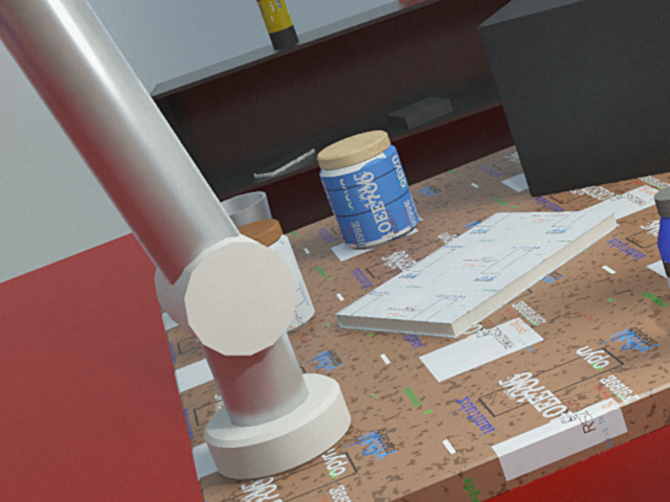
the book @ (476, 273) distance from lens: 49 inches
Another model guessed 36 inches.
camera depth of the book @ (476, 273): 49 inches
